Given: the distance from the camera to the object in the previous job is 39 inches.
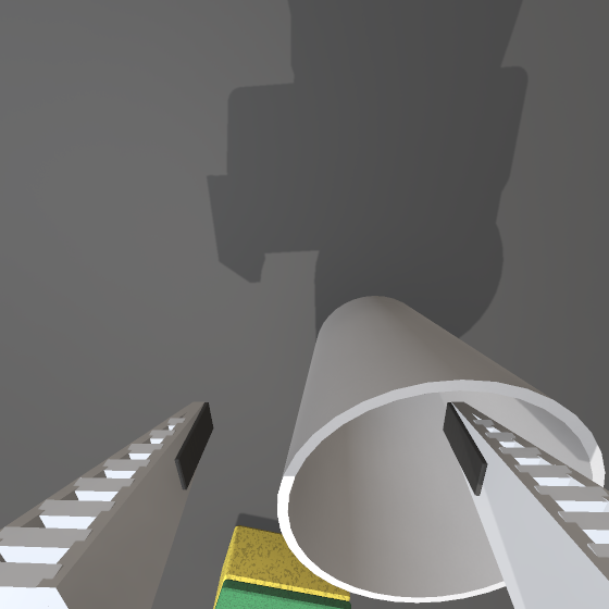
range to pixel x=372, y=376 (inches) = 3
